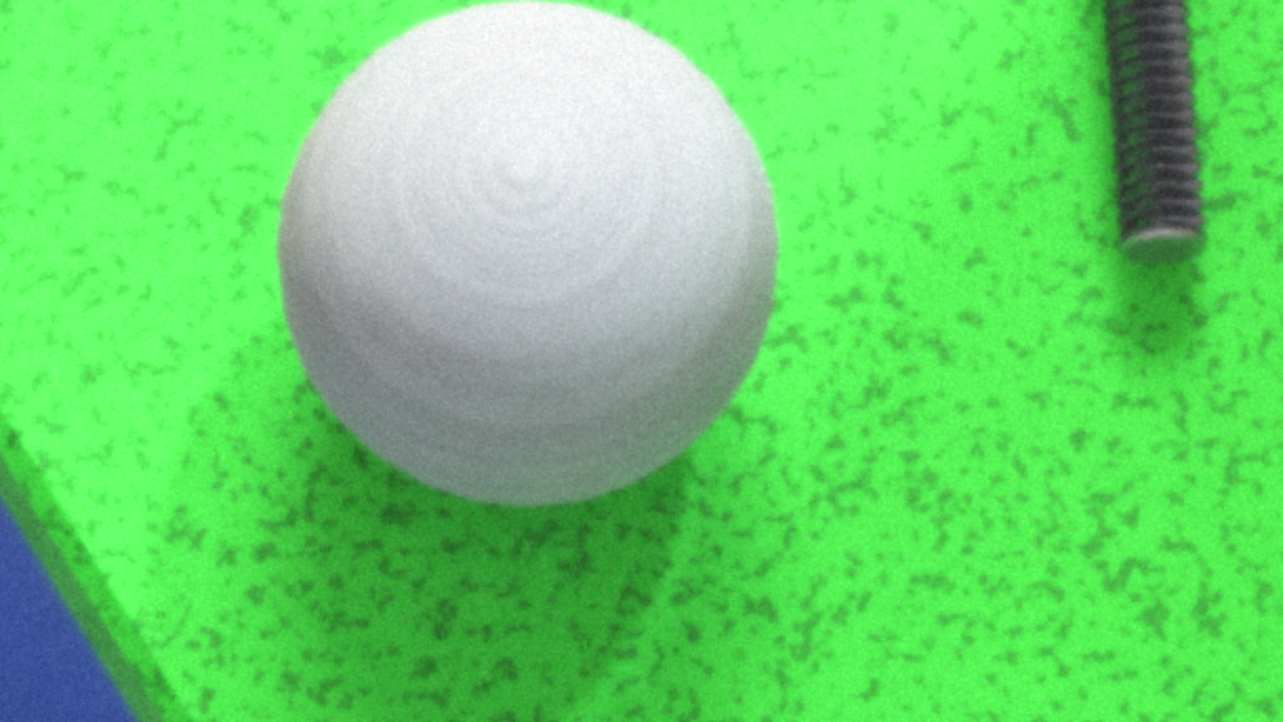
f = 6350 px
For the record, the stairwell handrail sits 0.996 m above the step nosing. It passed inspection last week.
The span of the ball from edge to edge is 0.042 m.
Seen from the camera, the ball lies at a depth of 0.52 m.
